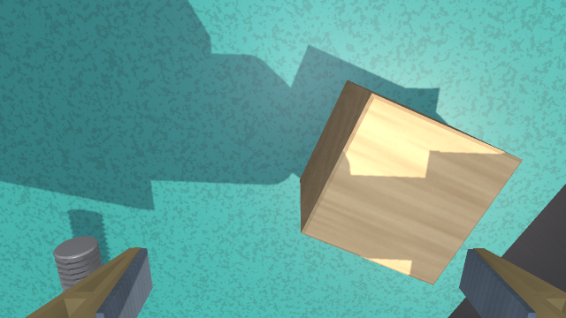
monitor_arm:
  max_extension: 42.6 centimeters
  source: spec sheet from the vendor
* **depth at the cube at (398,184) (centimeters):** 8.7
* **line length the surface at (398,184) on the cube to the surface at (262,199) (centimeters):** 6.8
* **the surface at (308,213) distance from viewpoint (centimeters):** 9.6
